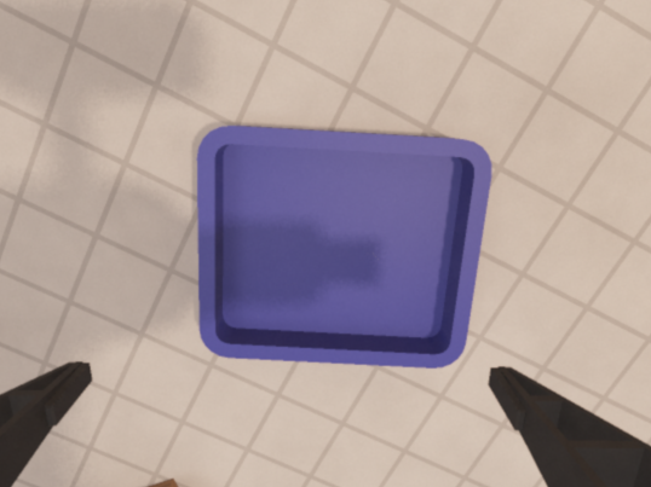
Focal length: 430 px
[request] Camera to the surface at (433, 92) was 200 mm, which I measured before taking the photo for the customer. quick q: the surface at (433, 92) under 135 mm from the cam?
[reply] No
